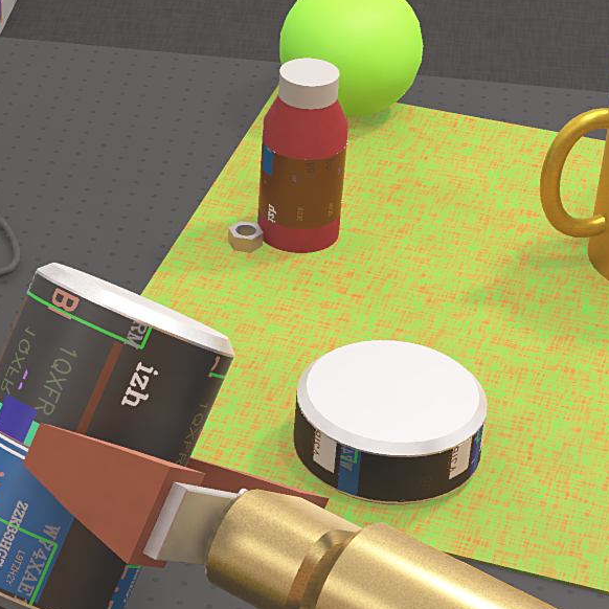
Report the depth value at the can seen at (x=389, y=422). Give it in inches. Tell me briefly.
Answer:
I'd estimate 36.3 inches.
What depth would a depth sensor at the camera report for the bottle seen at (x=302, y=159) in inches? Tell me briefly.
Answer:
Somewhere near 41.9 inches.
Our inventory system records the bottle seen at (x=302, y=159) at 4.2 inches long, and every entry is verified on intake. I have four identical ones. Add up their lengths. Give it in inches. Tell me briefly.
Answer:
That would be 16.8 inches.
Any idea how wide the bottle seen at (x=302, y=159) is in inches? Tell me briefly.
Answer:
1.7 inches
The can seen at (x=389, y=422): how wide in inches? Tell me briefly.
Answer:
3.4 inches wide.
